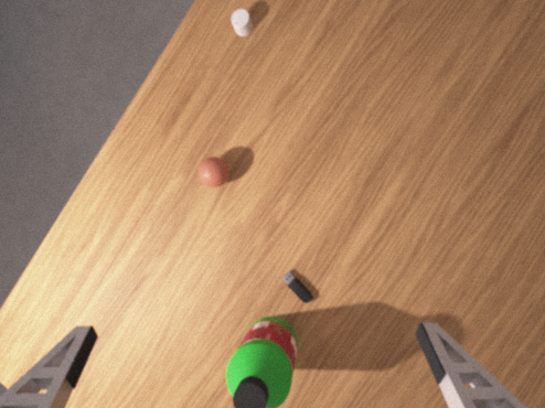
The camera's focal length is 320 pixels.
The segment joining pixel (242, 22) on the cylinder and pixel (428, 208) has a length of 336 millimetres.
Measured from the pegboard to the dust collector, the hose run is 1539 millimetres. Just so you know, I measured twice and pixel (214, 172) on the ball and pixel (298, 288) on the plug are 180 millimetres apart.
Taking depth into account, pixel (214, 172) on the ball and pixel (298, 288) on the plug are 180 millimetres apart.
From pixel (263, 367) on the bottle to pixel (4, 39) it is 1920 millimetres.
